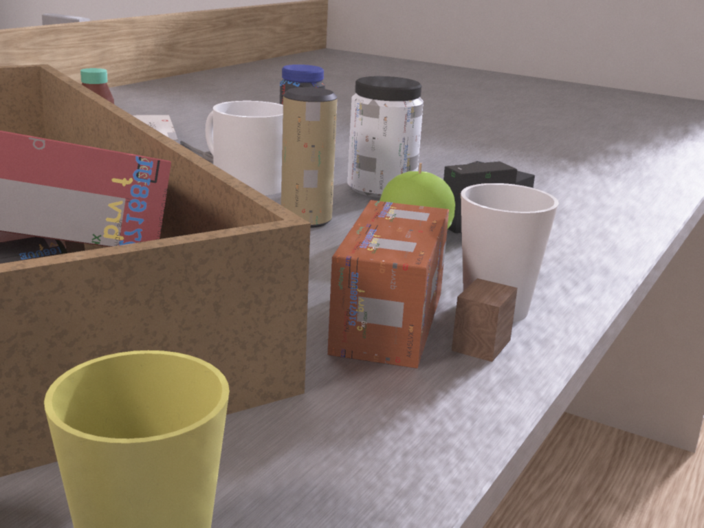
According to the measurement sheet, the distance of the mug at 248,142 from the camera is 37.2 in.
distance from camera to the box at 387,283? ~23.5 in.
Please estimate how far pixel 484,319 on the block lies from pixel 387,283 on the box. ~3.2 in.
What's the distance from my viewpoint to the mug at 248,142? 37.2 in.
